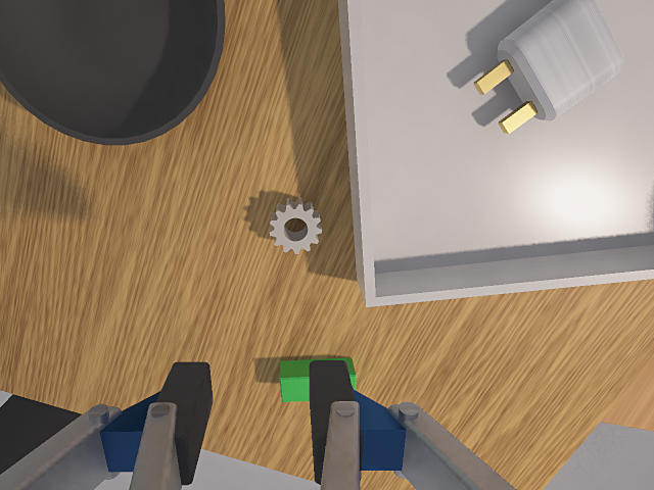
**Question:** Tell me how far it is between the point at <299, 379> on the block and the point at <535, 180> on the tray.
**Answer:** Close to 16.4 cm.

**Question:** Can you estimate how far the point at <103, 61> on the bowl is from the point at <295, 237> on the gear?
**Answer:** 12.3 cm or so.

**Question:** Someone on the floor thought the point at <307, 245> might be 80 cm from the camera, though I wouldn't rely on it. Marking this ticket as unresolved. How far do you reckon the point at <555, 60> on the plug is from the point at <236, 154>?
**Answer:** Approximately 14.4 cm.

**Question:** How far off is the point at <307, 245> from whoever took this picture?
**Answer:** Depth: 20.2 cm.

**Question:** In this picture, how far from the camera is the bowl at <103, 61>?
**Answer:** 17.3 cm, roughly.

